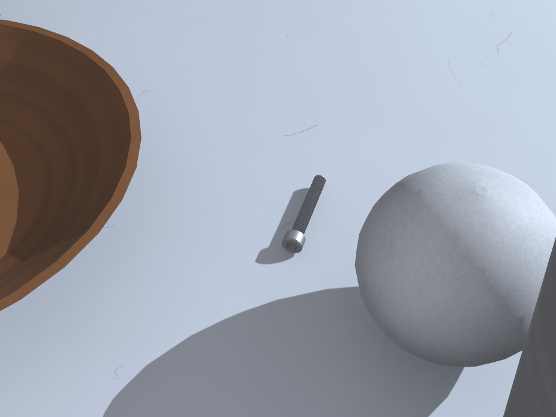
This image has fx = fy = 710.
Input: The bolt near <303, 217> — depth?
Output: 8.3 inches
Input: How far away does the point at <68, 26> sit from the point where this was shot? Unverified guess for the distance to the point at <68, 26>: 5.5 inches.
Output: 11.5 inches
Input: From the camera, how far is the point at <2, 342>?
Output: 7.1 inches
